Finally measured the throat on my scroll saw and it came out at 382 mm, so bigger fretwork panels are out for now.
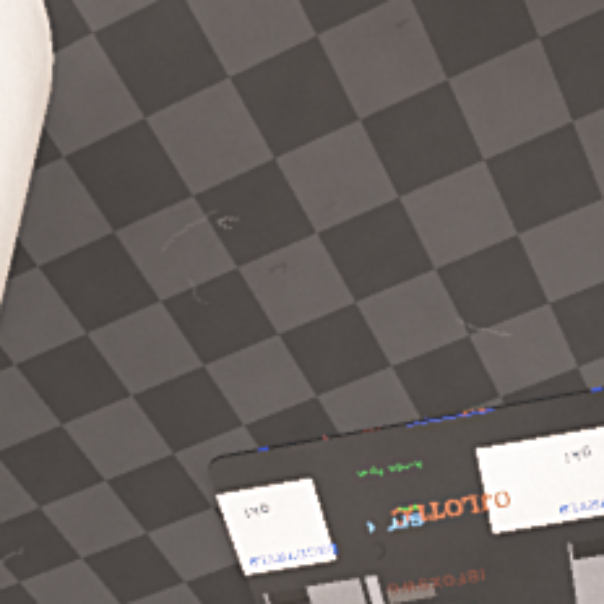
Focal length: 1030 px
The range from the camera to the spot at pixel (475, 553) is 198 mm.
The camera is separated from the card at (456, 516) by 193 mm.
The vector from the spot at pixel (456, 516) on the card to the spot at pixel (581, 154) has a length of 74 mm.
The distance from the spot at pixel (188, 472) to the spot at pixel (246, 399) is 20 mm.
